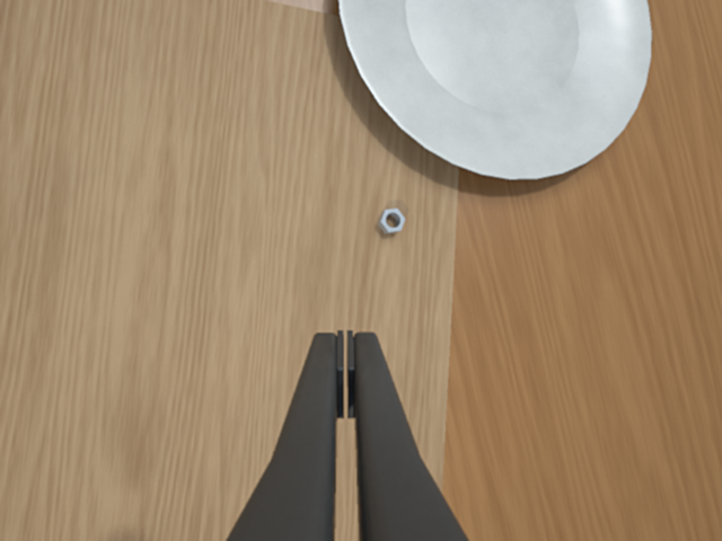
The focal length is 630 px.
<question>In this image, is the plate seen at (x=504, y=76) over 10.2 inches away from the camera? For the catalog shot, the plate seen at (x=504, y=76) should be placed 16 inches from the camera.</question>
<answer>Yes</answer>
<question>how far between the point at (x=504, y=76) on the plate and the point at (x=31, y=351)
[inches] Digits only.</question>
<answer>12.1</answer>
